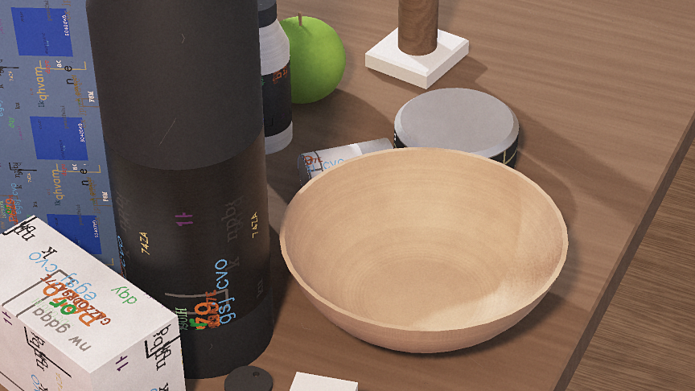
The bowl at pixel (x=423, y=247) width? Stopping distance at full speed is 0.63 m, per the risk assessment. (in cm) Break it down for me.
Distance from the camera ~ 89.5 cm
Edges: (281, 250), (566, 250)
Span in pixels = 566 - 281 = 285 px
Focal length ~ 1510 px
Physical span = distance from the camera * span in pixels / focal length = 89.5 * 285 / 1510 = 16.9 cm
